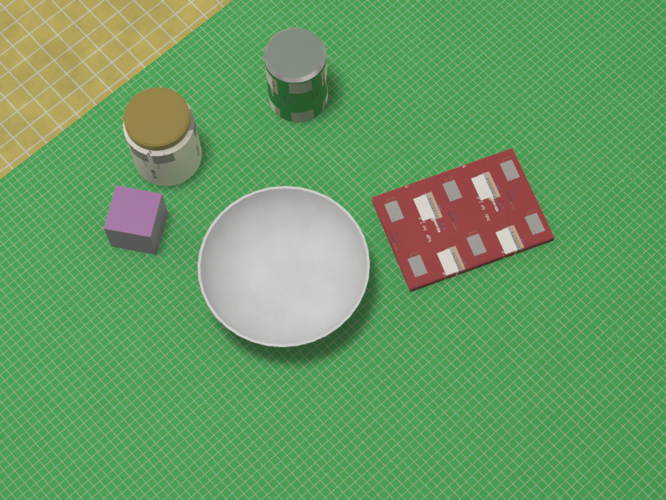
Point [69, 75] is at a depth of 8.3 feet.
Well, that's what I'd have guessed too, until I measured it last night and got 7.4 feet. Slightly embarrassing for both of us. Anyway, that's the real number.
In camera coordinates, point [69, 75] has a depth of 7.4 feet.
